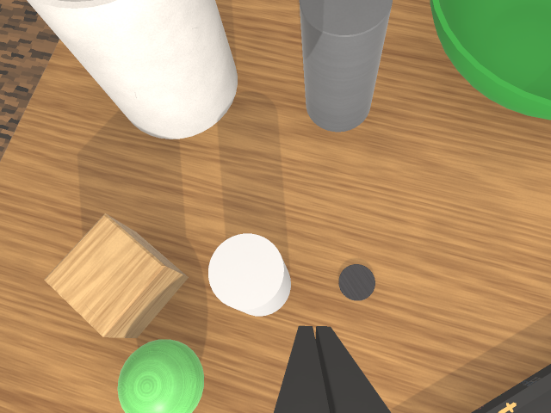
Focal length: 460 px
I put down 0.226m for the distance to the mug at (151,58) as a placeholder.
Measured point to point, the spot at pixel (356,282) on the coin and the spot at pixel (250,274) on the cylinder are 0.068m apart.
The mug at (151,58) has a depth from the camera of 0.205m.
